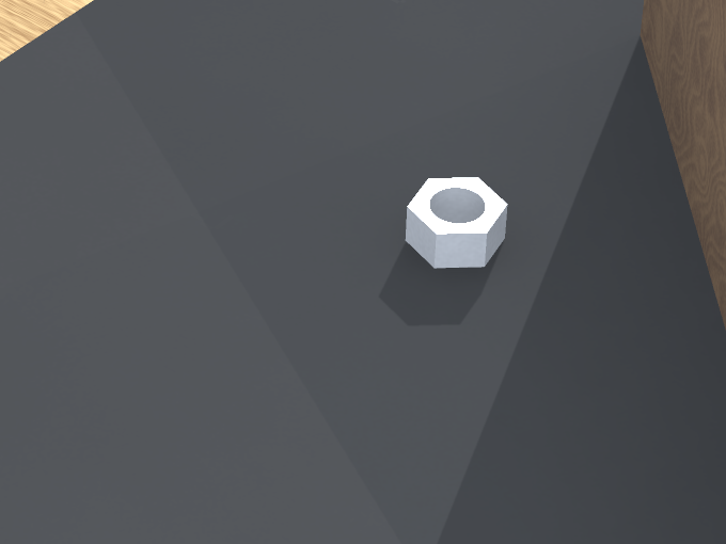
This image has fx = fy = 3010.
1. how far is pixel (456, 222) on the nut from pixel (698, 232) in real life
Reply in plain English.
The Euclidean distance from pixel (456, 222) on the nut to pixel (698, 232) measures 3.6 cm.
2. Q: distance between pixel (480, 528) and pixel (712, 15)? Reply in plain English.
As the crow flies, pixel (480, 528) to pixel (712, 15) is 8.5 cm.
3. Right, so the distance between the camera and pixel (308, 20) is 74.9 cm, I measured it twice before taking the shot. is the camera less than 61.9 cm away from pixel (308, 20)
no
